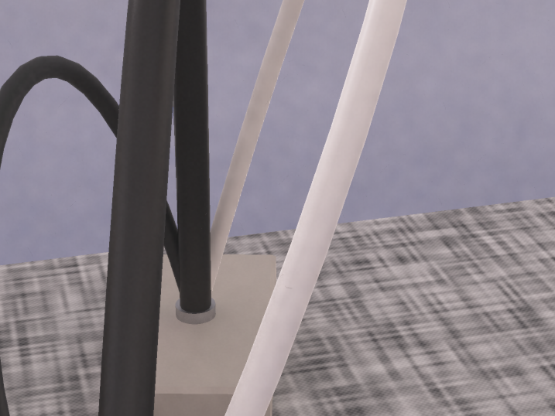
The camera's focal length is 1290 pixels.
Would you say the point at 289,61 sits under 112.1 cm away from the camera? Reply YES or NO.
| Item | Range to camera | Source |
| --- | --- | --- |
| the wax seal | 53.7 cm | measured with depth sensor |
YES
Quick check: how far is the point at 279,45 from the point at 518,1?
It comes to 52 cm.
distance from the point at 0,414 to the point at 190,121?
Somewhere around 18.3 cm.
